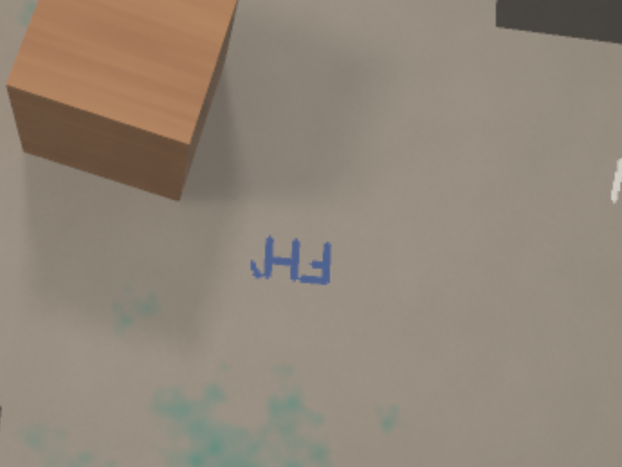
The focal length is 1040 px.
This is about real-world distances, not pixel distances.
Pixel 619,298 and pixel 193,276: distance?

Looks like 105 mm.

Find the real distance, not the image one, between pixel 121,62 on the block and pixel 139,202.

It comes to 41 mm.

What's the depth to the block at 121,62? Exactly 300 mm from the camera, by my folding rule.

That's given as 300 mm.

